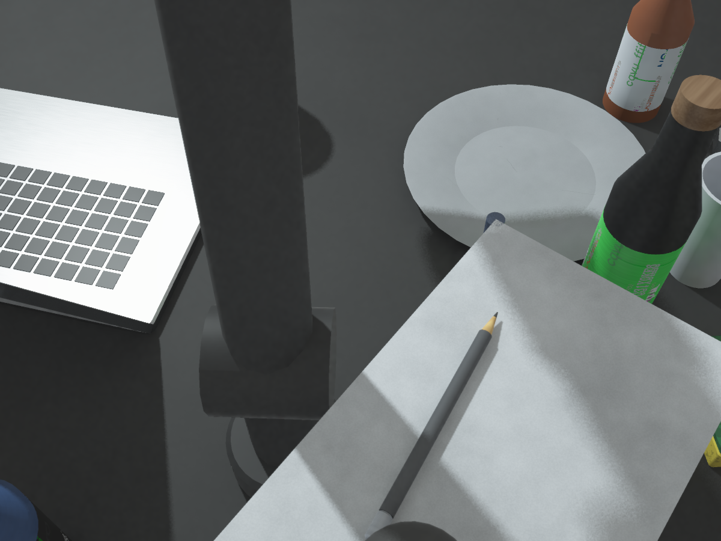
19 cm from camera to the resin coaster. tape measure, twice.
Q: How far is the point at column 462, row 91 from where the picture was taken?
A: about 78.3 cm
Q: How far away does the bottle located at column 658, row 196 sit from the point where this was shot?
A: about 47.6 cm
